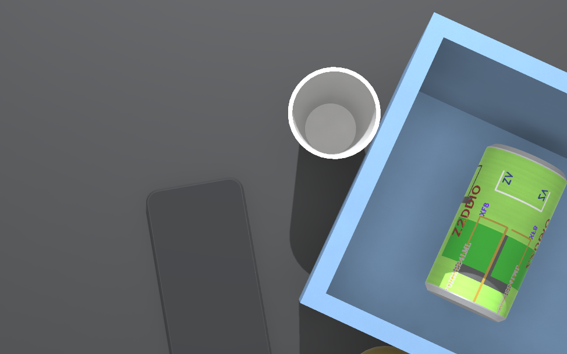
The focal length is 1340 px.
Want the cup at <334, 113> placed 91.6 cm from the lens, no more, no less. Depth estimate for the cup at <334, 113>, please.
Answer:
104.9 cm
